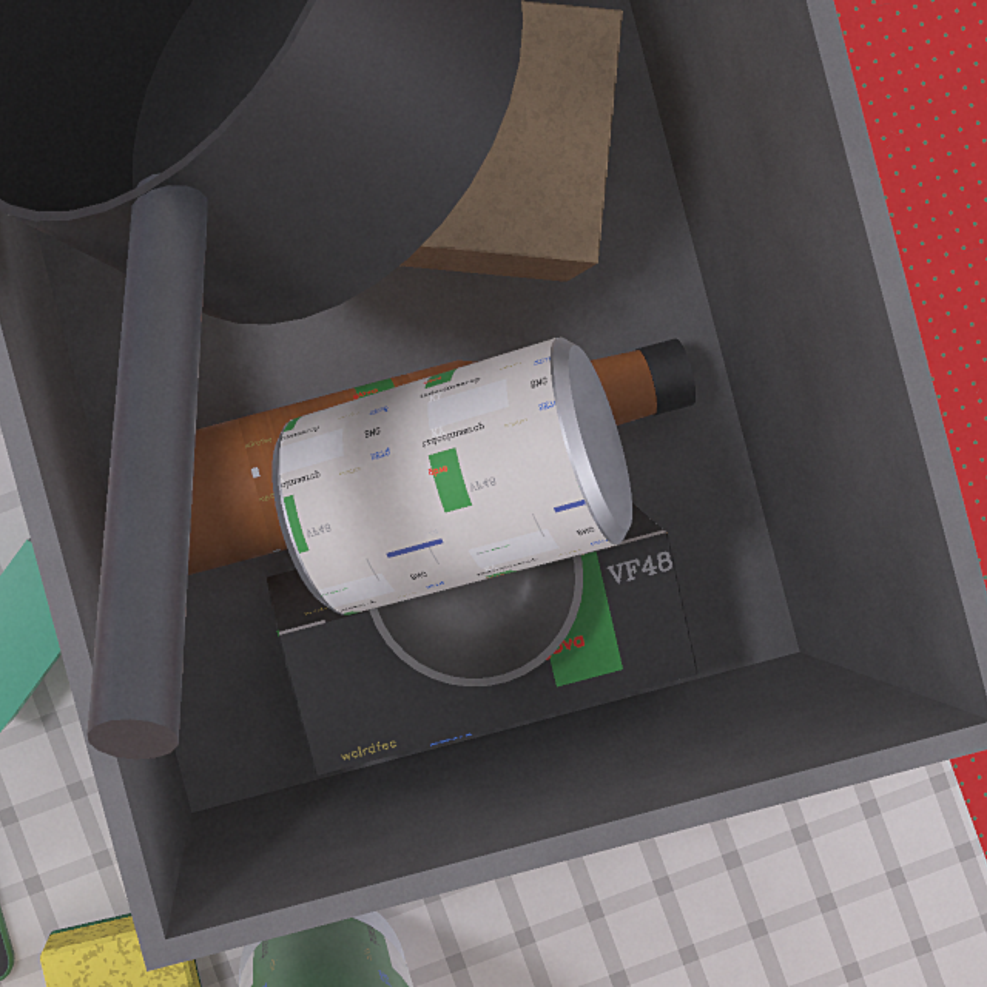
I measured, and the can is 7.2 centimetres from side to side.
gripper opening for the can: 7.2 centimetres
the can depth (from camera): 60.8 centimetres
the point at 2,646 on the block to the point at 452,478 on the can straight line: 25.5 centimetres
